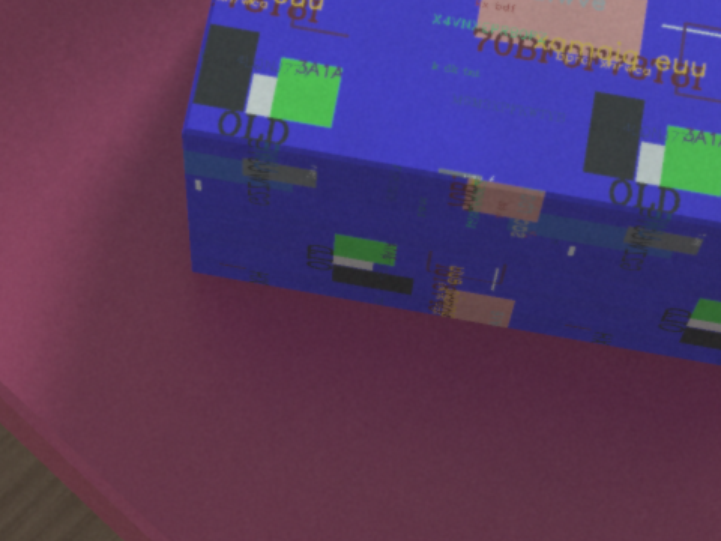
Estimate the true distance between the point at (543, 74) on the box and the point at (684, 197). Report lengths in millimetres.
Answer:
34mm
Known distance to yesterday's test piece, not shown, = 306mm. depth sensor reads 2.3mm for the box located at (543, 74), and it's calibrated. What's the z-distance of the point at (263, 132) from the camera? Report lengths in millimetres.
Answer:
418mm
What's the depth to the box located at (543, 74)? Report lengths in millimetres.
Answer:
2.3mm can't be right. It looks like about 424mm.
